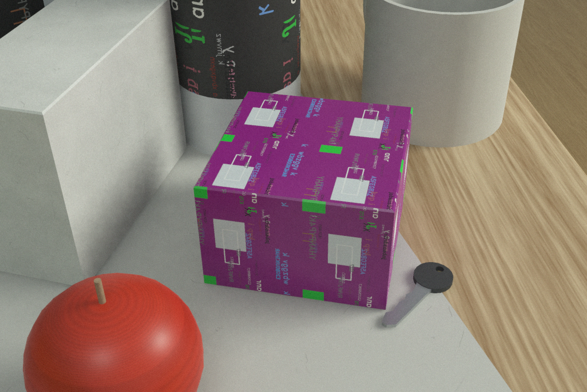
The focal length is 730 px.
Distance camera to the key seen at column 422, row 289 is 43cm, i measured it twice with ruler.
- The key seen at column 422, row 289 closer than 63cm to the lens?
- yes
